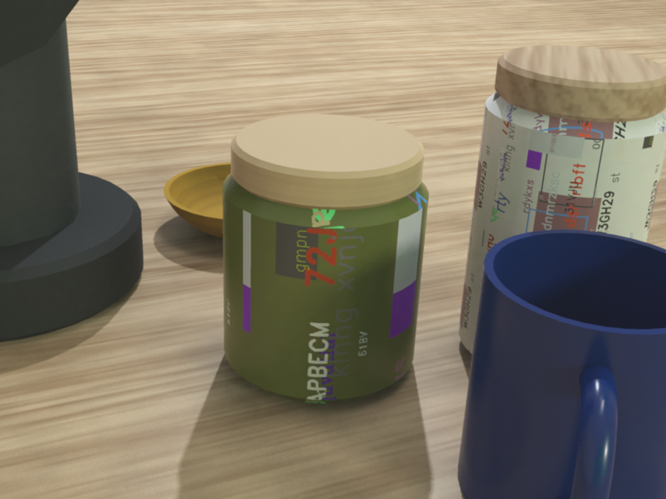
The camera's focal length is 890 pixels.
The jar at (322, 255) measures 8 cm across.
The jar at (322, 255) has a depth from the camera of 33.1 cm.
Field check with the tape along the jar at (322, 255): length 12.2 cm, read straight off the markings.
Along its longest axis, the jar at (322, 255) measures 12.2 cm.
